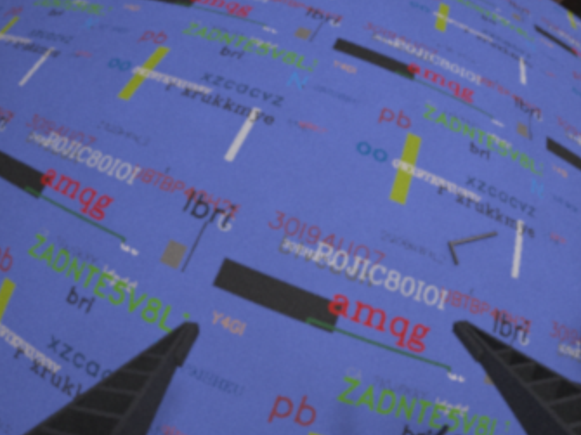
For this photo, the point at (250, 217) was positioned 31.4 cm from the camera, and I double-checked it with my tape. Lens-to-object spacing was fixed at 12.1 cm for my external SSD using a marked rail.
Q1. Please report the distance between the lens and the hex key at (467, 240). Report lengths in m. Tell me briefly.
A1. It's 0.32 m away.

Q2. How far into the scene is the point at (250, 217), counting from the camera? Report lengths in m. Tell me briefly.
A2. 0.314 m from the camera.

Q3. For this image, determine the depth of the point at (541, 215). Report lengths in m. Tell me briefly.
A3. 0.346 m.

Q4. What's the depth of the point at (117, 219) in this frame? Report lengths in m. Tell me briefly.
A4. The camera is 0.302 m from the point at (117, 219).

